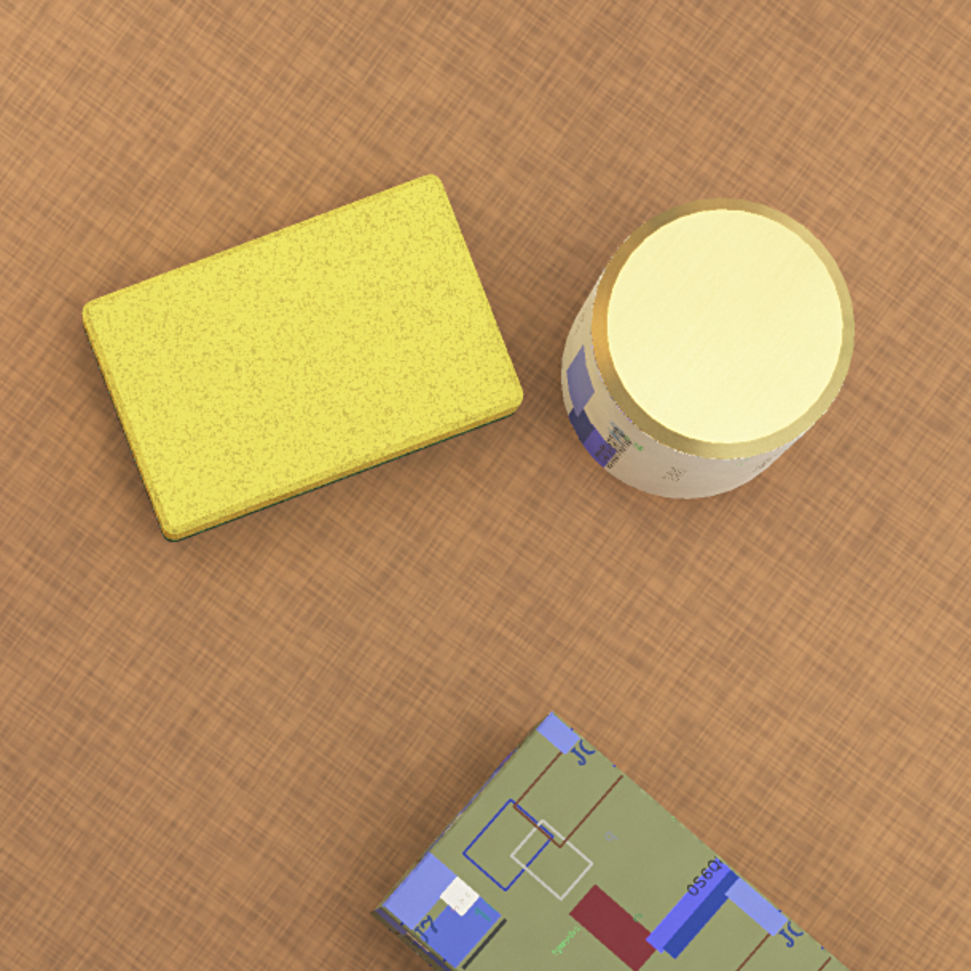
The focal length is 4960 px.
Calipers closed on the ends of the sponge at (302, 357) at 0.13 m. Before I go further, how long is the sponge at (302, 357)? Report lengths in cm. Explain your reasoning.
Real span = 13.0 cm (given)
So the length is 13.0 cm.
